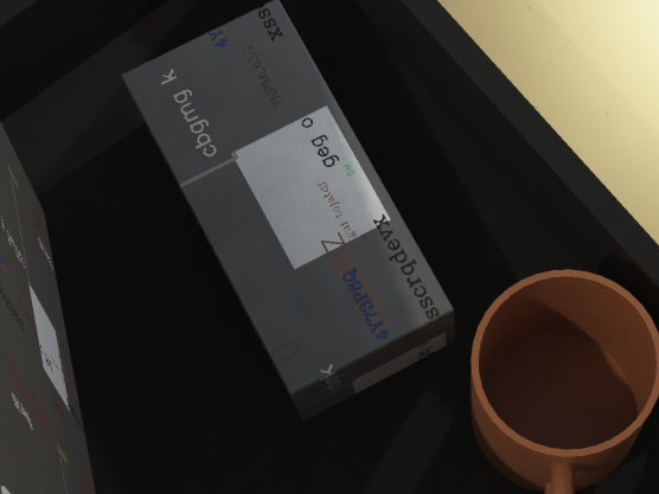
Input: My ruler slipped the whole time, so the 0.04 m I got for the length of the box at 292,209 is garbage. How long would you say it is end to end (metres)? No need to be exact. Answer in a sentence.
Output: The true length of the box at 292,209, not its pixel size, is 0.18 m.
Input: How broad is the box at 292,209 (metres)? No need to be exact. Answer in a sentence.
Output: For the box at 292,209, the width is 0.08 m.
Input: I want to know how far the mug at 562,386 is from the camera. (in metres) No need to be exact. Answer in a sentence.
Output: The depth of the mug at 562,386 is 0.73 m.
